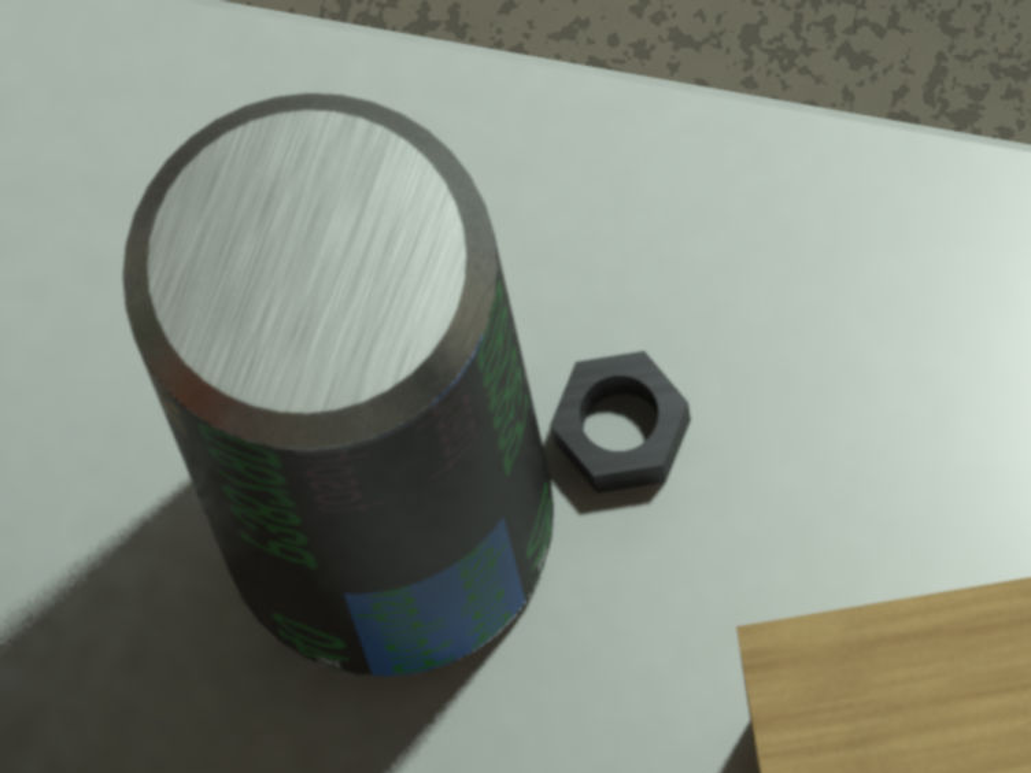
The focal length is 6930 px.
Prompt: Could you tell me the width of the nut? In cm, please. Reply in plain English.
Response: Edge to edge, the nut spans 2 centimeters.

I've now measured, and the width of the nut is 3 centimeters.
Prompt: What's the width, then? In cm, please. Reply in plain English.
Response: The true width of the nut is 3 centimeters.

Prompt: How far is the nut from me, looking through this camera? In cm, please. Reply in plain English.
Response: In camera coordinates, the nut has a depth of 153 centimeters.

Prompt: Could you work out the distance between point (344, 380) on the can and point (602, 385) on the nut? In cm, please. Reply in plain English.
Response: From point (344, 380) on the can to point (602, 385) on the nut it is 19 centimeters.

